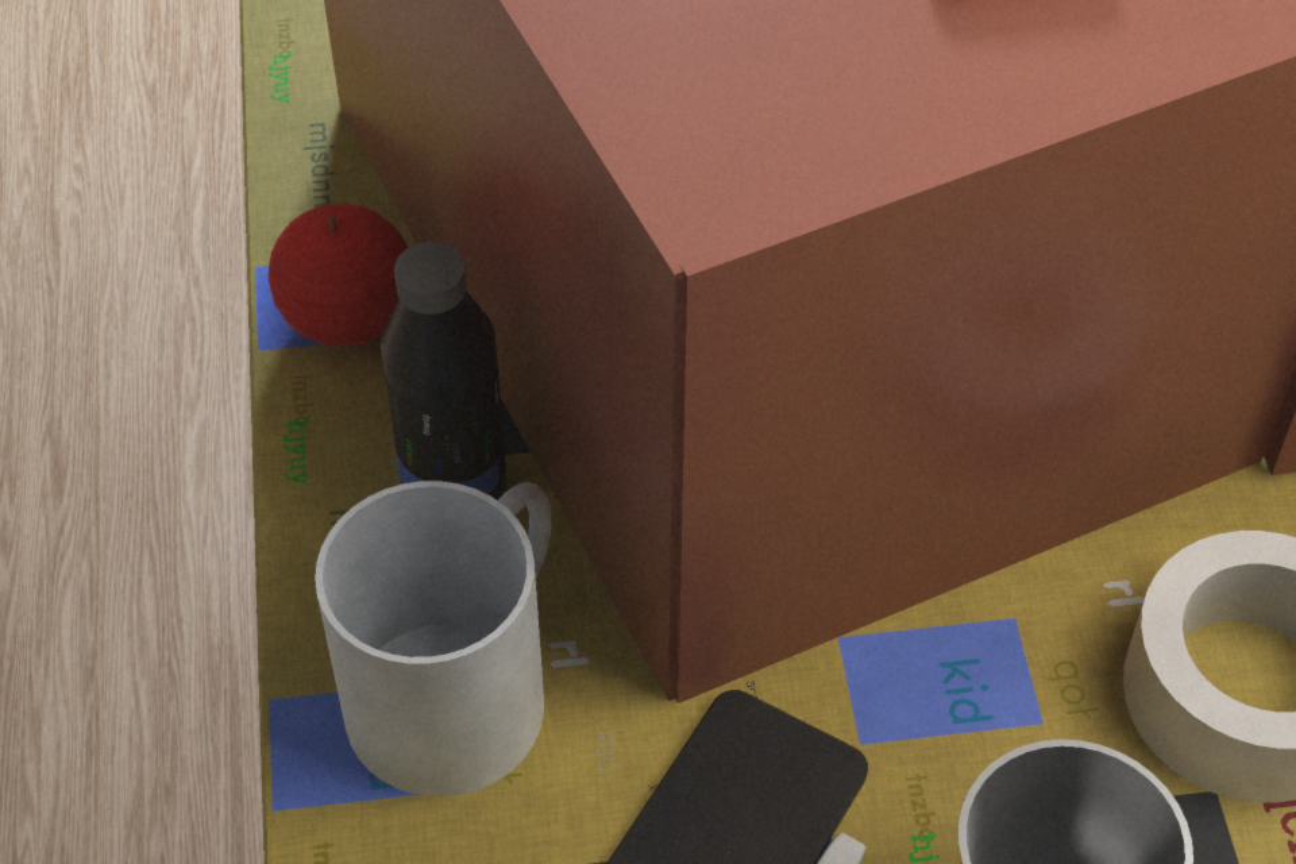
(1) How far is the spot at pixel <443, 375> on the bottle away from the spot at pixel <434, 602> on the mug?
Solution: 10.9 centimetres
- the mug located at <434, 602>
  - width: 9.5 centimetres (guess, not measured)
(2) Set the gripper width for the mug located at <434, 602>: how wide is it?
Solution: 9 centimetres
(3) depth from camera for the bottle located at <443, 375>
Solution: 99.2 centimetres
